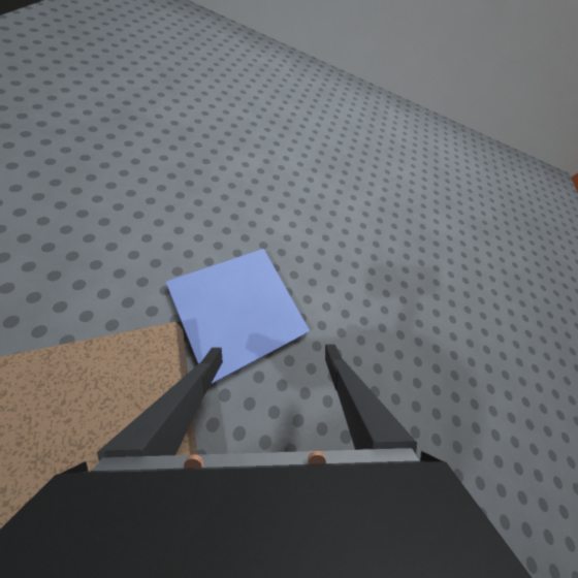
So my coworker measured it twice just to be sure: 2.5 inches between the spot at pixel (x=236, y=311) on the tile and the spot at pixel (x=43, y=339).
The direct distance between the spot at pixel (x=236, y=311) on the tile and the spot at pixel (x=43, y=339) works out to 2.5 inches.
